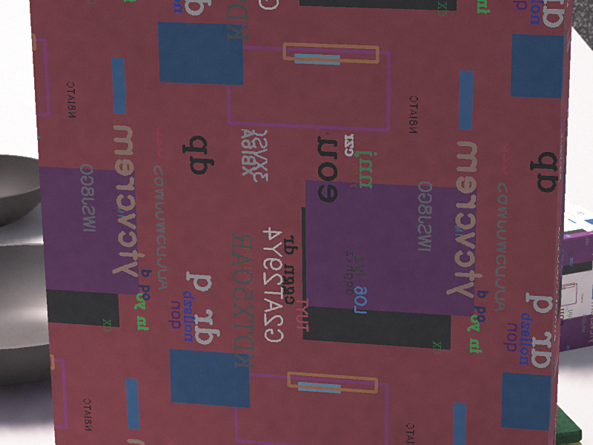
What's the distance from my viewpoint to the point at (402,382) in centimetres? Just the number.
77.1
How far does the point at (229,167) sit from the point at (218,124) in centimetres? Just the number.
1.9
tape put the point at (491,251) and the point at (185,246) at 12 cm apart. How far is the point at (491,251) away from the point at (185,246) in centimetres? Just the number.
12
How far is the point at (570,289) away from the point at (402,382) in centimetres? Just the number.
28.1
